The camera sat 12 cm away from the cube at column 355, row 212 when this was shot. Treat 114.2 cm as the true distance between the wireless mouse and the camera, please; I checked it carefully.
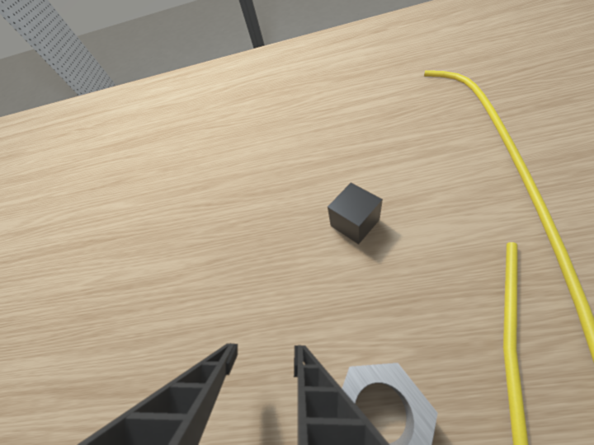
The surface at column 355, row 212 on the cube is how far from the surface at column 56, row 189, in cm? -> 23.9 cm
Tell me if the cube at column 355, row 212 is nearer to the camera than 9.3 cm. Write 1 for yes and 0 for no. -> 0
